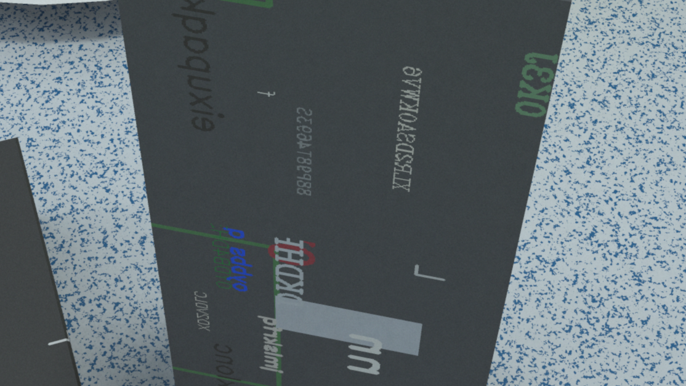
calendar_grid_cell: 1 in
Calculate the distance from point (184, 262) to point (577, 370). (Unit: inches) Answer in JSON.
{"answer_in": 6.7}
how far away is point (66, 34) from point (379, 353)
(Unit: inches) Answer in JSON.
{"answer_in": 9.5}
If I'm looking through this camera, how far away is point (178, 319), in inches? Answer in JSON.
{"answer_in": 11.5}
